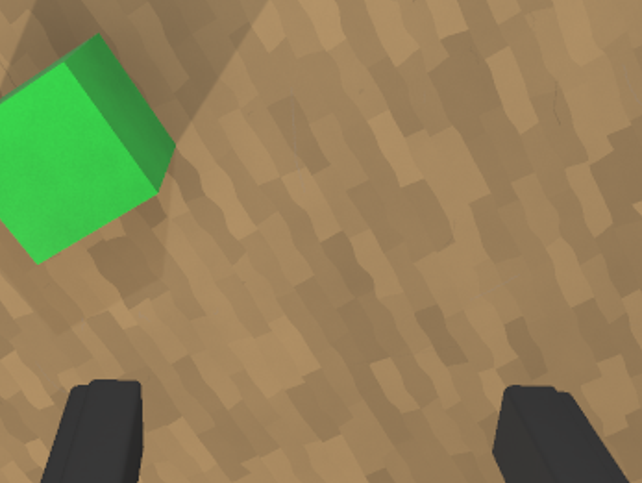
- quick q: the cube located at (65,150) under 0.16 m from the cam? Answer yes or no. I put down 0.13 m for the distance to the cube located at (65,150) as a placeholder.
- No
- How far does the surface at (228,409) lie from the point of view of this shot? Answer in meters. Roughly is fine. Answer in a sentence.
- Seen from the camera, the surface at (228,409) lies at a depth of 0.32 m.
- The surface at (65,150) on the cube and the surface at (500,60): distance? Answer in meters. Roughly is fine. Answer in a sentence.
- The direct distance between the surface at (65,150) on the cube and the surface at (500,60) works out to 0.15 m.
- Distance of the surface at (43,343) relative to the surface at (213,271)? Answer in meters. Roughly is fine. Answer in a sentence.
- In the real scene, the surface at (213,271) and the surface at (43,343) are separated by 0.08 m, point to point.
